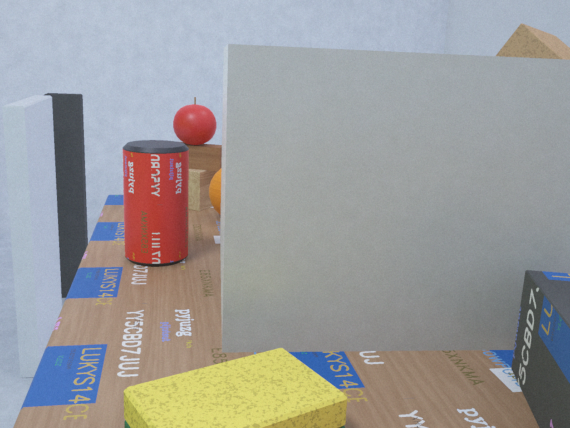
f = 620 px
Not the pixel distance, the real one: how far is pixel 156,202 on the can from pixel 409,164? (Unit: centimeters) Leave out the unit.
27.9

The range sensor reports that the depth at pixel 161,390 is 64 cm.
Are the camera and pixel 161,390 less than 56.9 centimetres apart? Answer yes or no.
no

